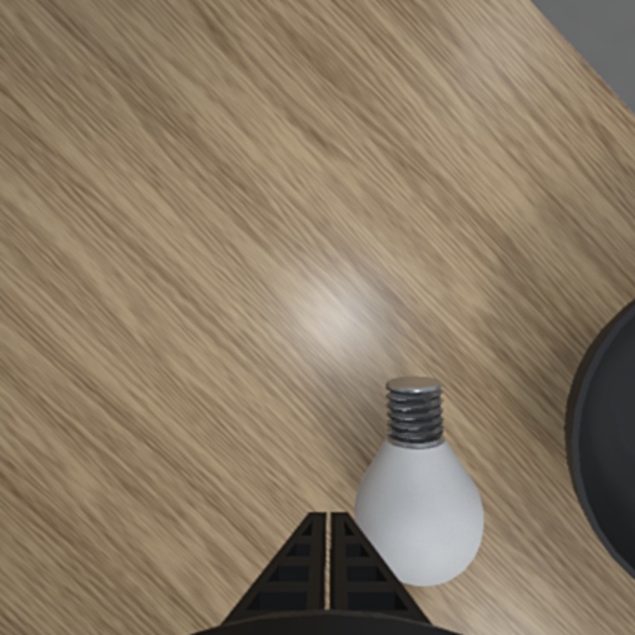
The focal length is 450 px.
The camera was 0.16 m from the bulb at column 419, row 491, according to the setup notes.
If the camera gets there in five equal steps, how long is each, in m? 0.032
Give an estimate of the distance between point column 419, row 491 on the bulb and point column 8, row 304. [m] 0.185
